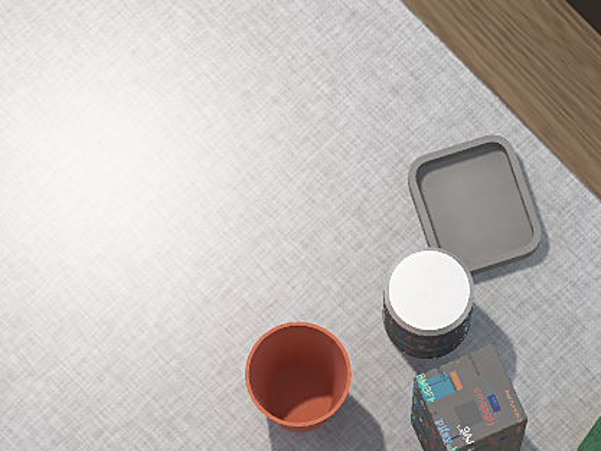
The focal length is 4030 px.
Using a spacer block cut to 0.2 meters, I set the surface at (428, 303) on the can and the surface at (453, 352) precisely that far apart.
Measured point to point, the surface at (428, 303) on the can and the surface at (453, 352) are 0.2 meters apart.
